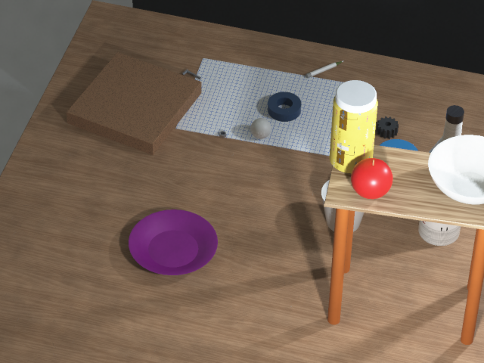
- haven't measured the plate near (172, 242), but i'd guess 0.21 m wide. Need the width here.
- 0.16 m
